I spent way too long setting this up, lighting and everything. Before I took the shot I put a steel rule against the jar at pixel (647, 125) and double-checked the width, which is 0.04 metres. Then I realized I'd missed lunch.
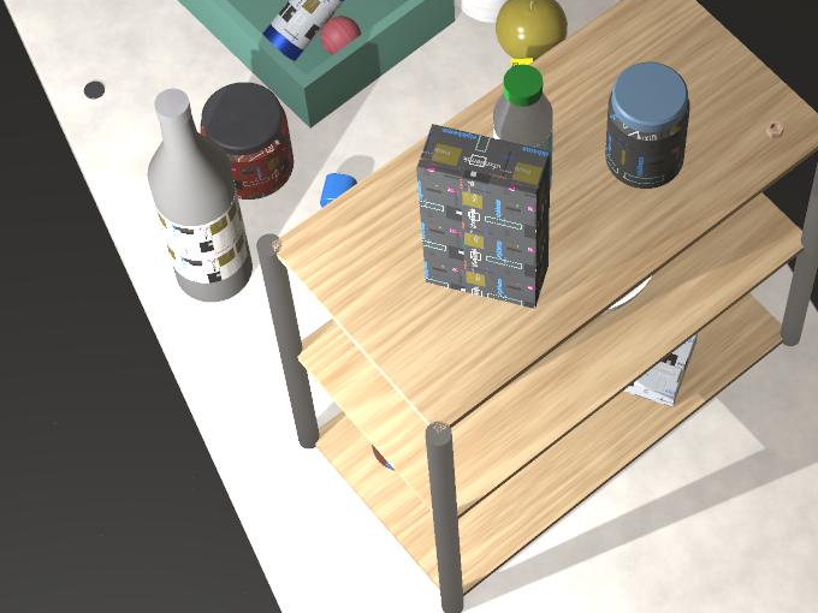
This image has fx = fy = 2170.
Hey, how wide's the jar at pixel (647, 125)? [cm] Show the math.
Real span ≈ 4.0 cm (your figure)
No estimate is needed, so the answer is 4.0 cm.
